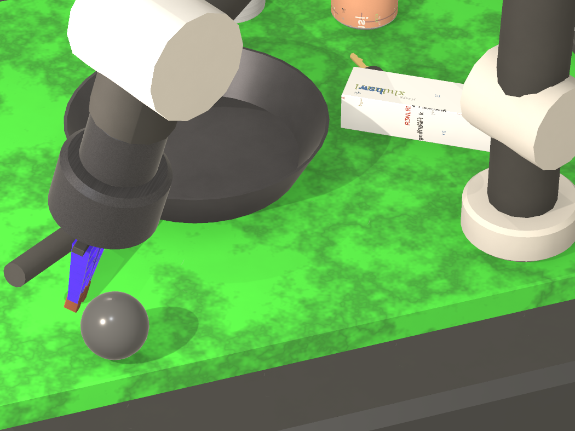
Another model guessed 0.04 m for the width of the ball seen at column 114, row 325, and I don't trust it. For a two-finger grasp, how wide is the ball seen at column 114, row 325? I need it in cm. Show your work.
Distance from the camera ~ 217.7 cm
Endpoints: (80, 325), (148, 325)
Apparent span = 148 - 80 = 68 px
Focal length ~ 2650 px
Physical span = distance from the camera * apparent span / focal length = 217.7 * 68 / 2650 = 5.6 cm
